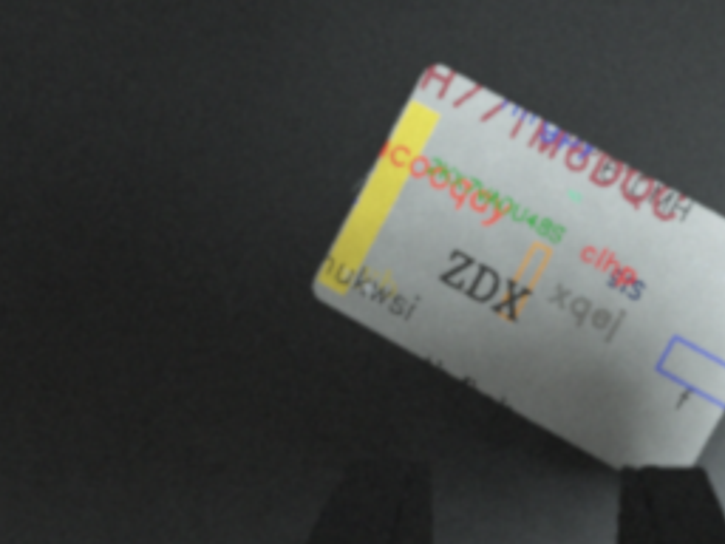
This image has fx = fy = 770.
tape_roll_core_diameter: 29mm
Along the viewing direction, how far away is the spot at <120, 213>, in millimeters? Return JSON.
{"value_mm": 182}

